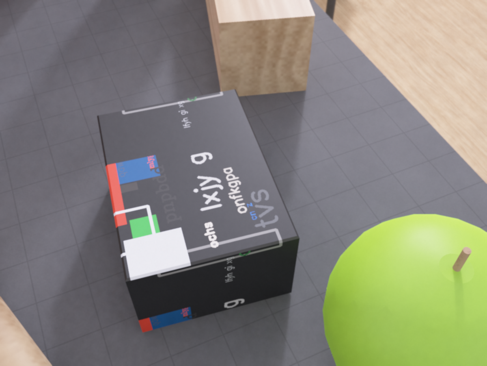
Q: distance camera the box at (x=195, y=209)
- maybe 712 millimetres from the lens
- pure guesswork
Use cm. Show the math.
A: Physical size ≈ 6.5 cm
Edge pixels: (115, 225), (275, 182)
Apparent size = √((275 − 115)² + (225 − 182)²) = 166 px
Focal length ≈ 530 px
Distance from the camera = focal length × physical size ÷ apparent size = 530 × 6.5 ÷ 166 = 20.8 cm
